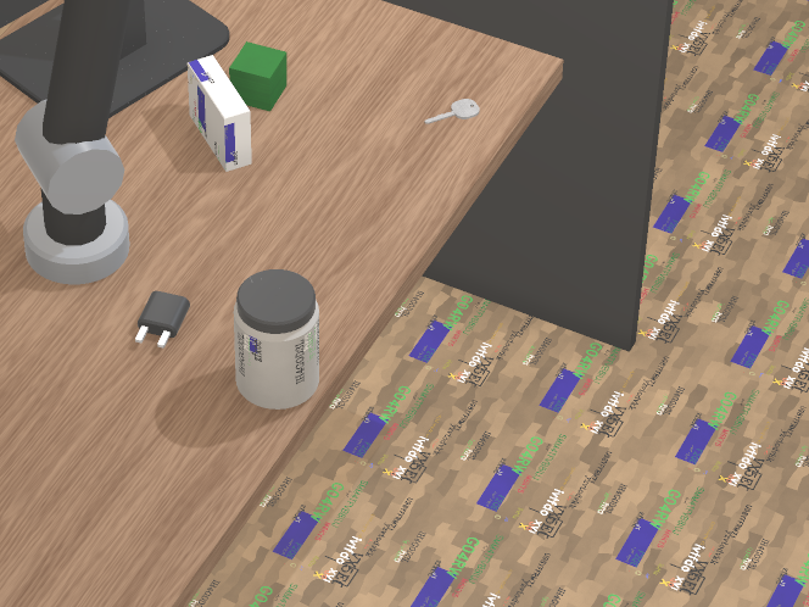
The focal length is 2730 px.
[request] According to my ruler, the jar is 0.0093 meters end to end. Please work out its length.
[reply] About 0.13 meters, going by the photo. Is 0.0093 meters a typo?
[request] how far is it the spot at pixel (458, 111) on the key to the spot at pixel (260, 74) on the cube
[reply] 0.21 meters
